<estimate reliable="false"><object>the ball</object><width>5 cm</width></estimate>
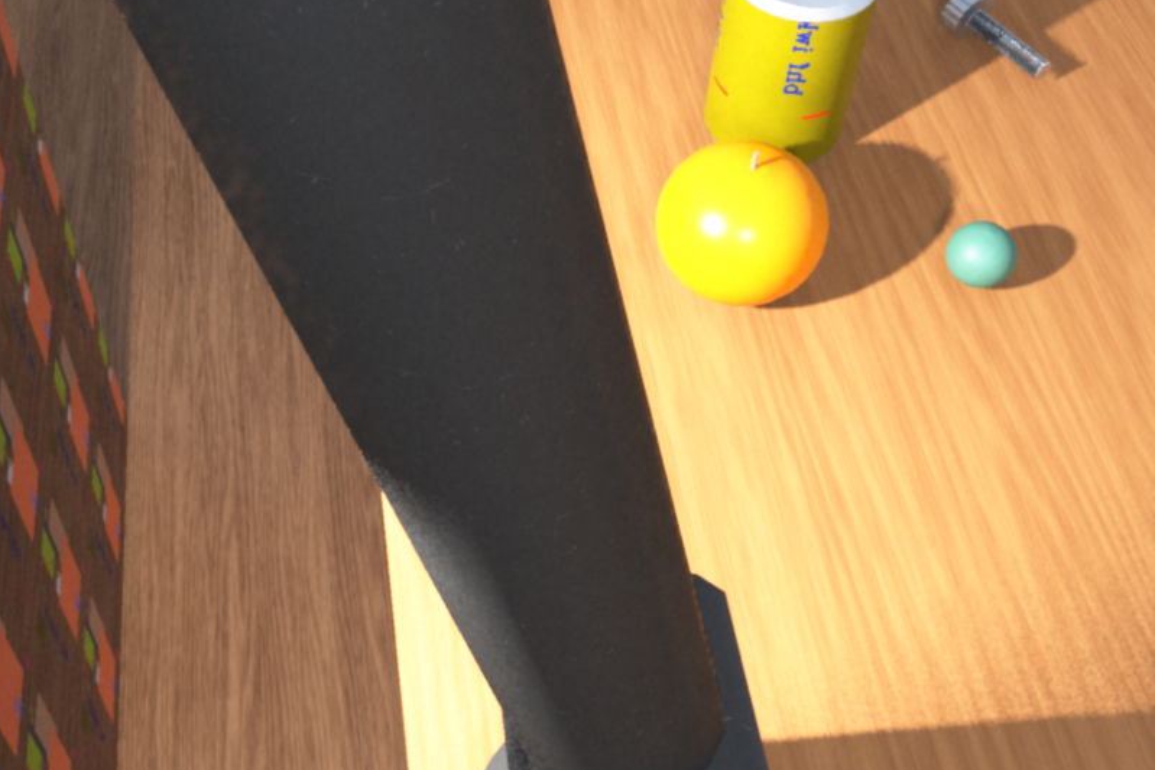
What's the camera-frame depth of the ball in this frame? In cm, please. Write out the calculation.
Real size ~ 3.2 cm
Edge pixels: (957, 279), (1005, 231)
Size in pixels = sqrt((1005 - 957)**2 + (279 - 231)**2) = 68 px
Focal length ~ 1480 px
Depth = focal length * real size / size in pixels = 1480 * 3.2 / 68 = 69.6 cm
